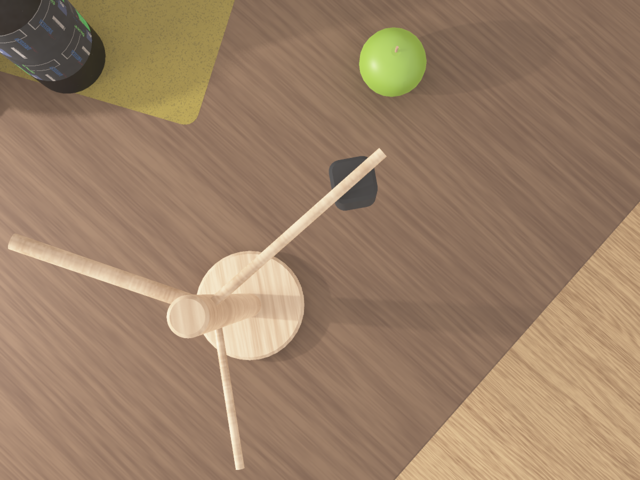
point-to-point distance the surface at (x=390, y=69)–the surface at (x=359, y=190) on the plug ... 0.281 meters
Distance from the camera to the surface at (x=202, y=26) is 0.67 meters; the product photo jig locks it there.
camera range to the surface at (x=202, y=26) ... 0.67 meters
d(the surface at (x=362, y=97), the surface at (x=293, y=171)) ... 0.104 meters
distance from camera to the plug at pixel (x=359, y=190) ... 0.363 meters
